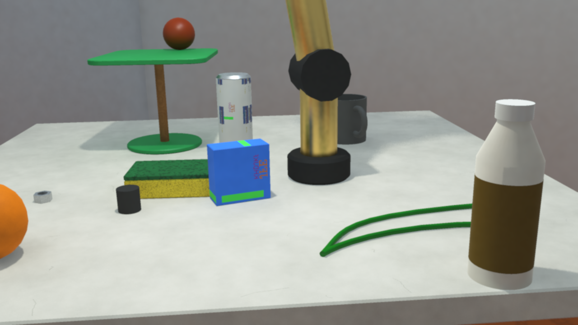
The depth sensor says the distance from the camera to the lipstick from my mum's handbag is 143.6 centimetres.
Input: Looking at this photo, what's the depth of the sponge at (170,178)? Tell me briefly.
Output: The sponge at (170,178) sits about 70.9 centimetres away.
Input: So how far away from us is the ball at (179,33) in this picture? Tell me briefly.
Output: Looks like 97.9 centimetres.
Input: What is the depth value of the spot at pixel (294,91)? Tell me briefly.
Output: Its depth is about 366.8 centimetres.
